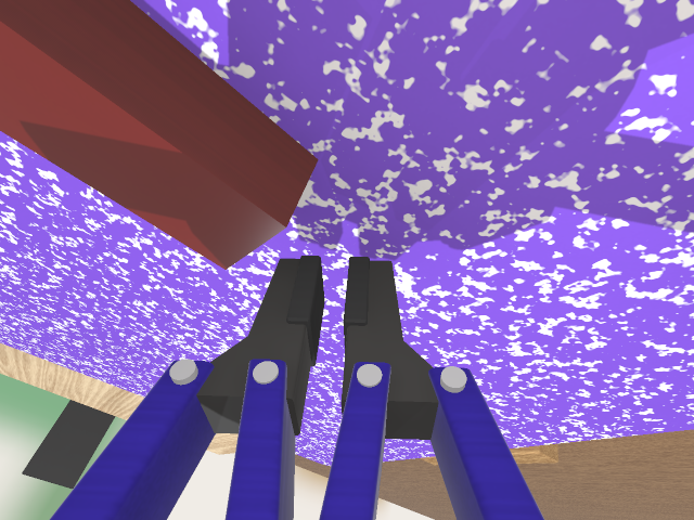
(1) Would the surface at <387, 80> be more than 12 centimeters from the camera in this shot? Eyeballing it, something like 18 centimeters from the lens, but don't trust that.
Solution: No.
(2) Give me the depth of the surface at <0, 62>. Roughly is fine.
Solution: 7 centimeters.
